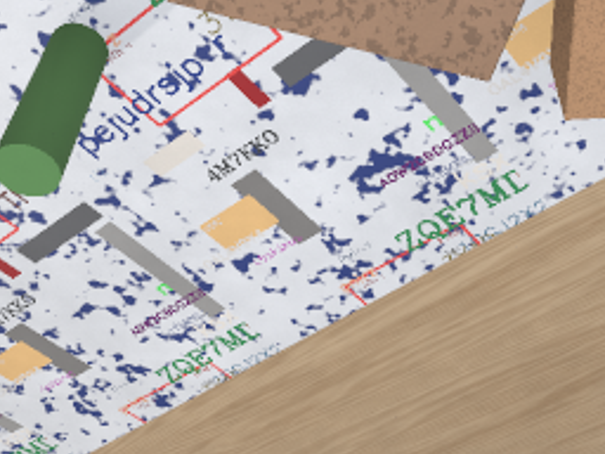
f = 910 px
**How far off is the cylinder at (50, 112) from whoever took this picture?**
The camera is 0.34 metres from the cylinder at (50, 112).

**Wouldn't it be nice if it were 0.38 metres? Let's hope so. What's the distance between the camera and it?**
0.34 metres from the camera.

